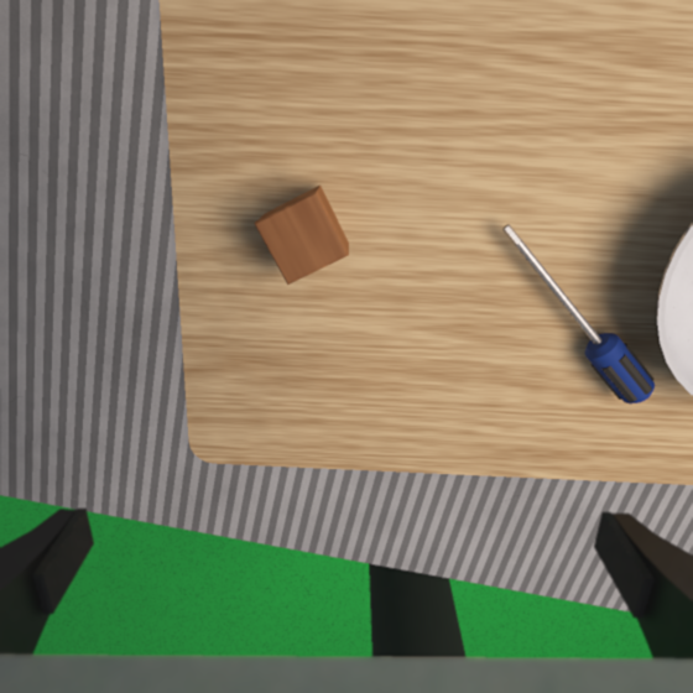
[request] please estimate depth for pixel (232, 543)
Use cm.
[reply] About 133.1 cm.
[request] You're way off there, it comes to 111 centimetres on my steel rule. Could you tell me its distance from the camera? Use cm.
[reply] 111 cm.
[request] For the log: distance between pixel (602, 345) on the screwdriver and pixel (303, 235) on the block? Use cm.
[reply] About 13.1 cm.
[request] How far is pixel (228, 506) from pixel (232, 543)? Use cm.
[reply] About 90.5 cm.
